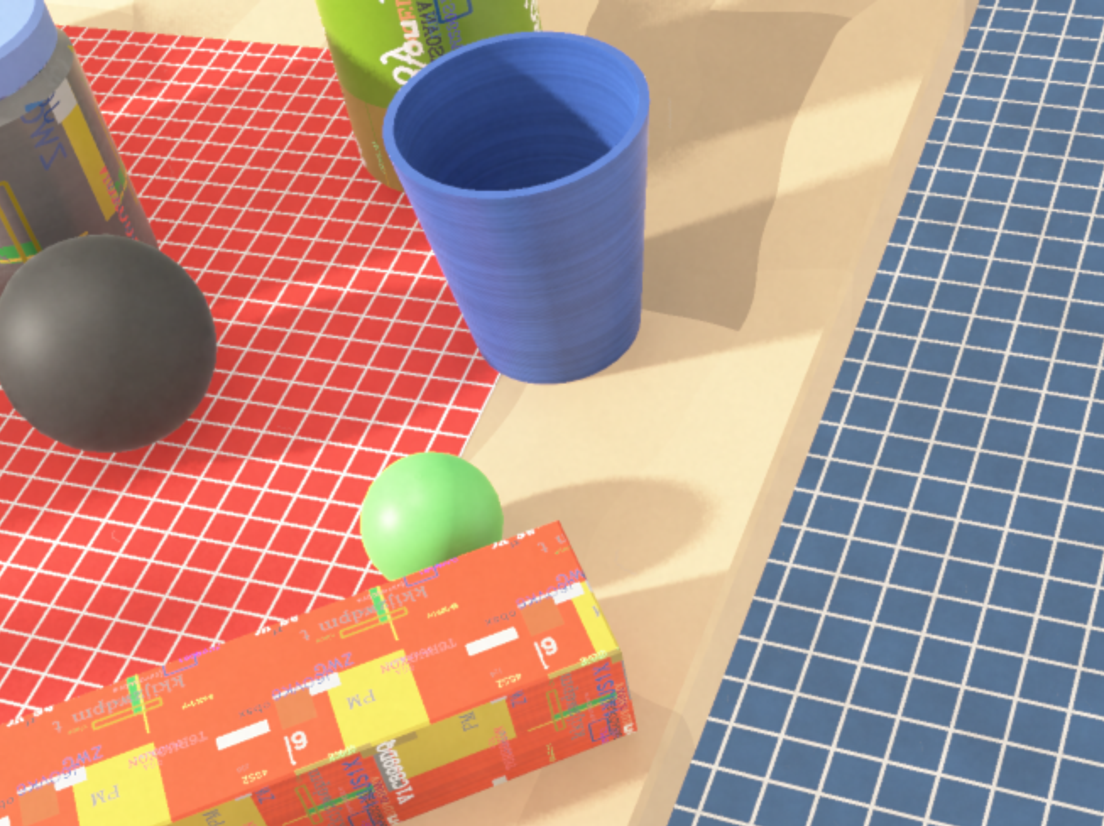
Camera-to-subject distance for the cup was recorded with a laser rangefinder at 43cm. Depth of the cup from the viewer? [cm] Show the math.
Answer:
Distance = 43.0 cm (as stated)
So the depth is 43.0 cm.
